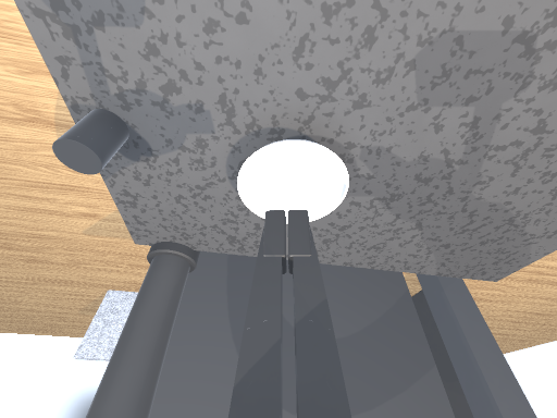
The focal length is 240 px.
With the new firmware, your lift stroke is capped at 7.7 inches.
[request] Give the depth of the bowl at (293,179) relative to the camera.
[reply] 12.1 inches.
